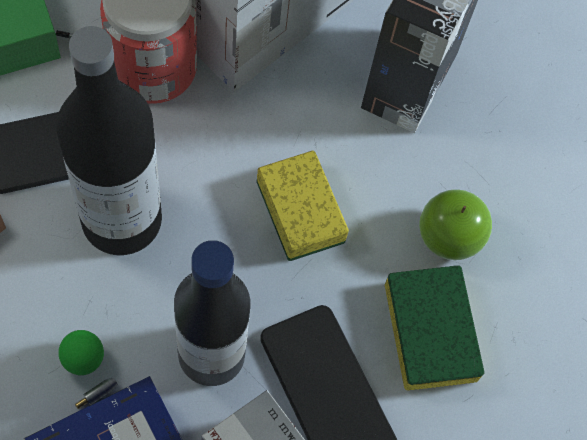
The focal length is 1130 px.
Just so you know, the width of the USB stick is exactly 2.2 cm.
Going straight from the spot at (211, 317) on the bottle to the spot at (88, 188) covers 15.6 cm.
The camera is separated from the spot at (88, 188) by 90.9 cm.
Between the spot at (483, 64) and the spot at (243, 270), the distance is 32.3 cm.
